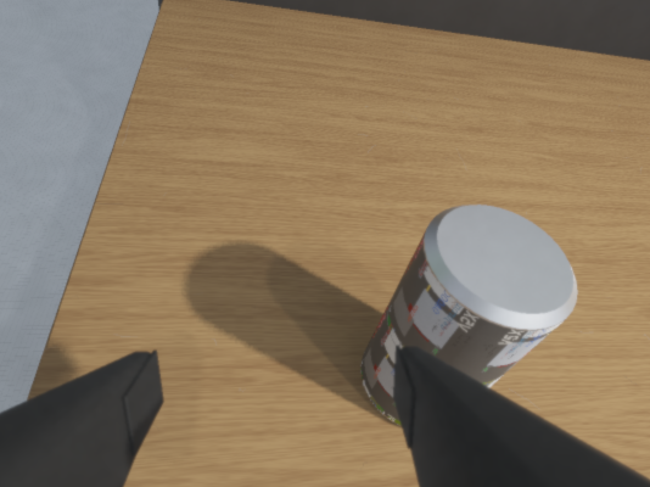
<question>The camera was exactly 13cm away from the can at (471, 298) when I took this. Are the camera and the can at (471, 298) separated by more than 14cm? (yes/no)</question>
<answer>no</answer>
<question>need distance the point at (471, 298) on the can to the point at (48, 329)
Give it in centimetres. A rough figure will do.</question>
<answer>80</answer>
